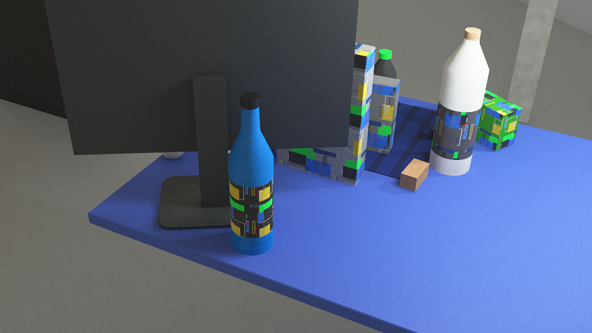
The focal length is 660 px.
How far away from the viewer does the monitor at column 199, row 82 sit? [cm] It's about 113.6 centimeters away.
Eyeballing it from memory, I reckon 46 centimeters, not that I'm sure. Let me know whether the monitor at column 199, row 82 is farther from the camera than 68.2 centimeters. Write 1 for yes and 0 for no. 1
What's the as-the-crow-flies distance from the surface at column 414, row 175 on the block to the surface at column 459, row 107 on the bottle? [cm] About 16.4 centimeters.
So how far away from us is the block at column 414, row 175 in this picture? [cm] It's about 134.9 centimeters away.
